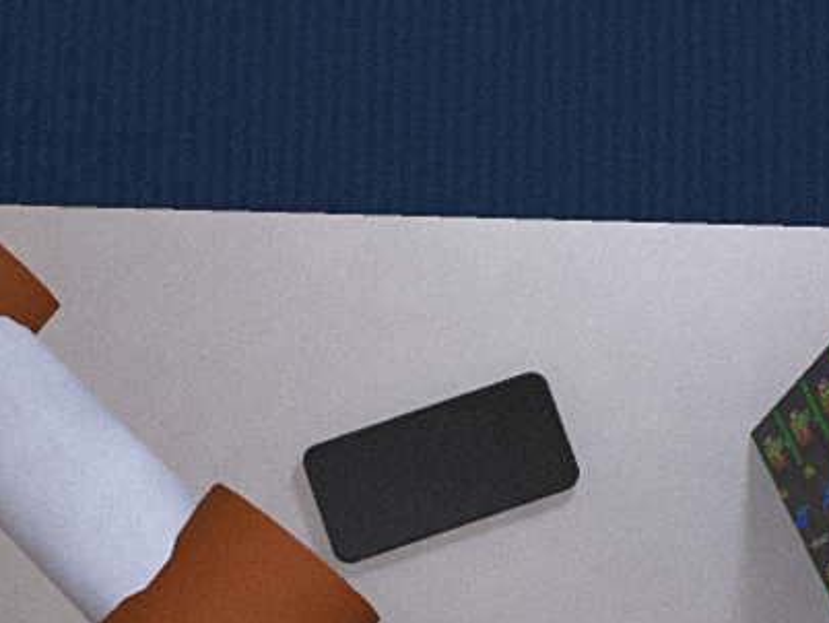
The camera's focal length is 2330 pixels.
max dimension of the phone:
0.5 ft
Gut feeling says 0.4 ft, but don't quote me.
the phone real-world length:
0.5 ft
